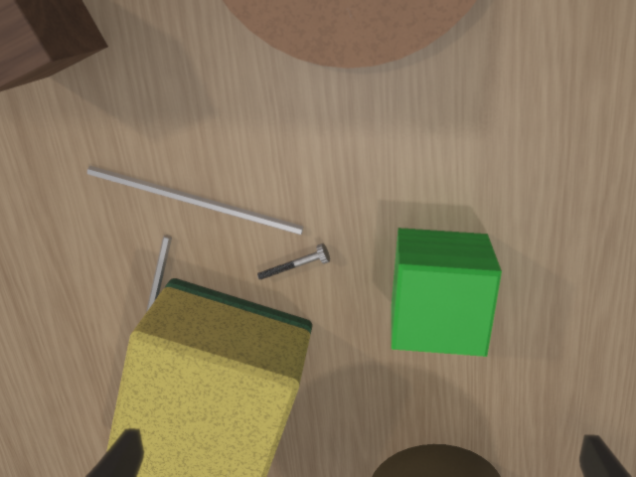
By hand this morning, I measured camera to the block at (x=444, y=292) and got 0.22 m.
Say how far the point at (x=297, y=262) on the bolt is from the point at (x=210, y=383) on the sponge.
0.061 m

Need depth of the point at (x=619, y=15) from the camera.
0.209 m

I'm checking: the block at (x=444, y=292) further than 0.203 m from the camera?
yes

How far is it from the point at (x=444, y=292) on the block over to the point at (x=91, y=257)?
0.159 m

